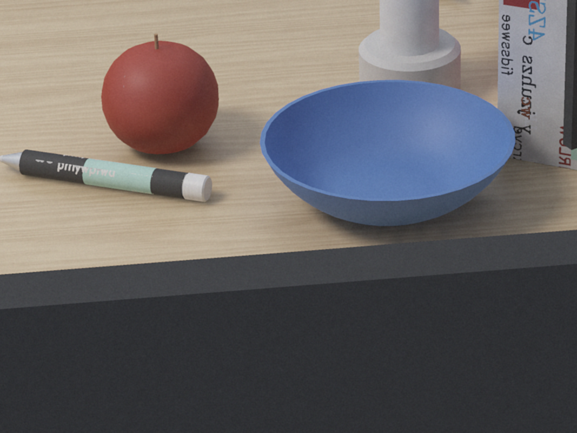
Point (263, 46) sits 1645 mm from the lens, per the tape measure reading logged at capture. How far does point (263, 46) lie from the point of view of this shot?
1645 mm

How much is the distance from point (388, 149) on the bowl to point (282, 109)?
75 mm

